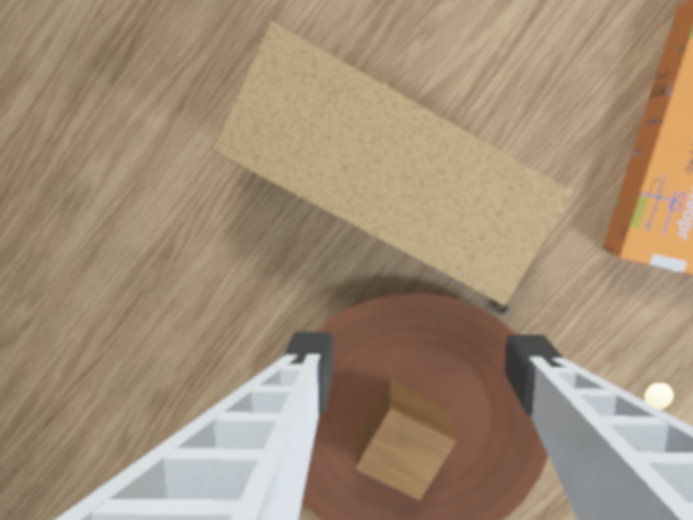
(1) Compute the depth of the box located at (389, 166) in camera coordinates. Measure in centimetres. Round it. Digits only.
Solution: 32
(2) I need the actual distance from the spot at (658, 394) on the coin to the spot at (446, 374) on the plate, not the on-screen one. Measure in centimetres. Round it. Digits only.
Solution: 16
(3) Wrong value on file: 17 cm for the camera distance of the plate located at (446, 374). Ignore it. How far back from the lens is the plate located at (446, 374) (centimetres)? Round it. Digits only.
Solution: 42
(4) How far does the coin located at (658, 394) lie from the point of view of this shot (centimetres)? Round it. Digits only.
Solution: 41
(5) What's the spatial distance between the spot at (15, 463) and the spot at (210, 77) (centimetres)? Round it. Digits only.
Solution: 33
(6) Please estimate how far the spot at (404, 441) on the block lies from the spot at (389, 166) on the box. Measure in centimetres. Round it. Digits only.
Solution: 18
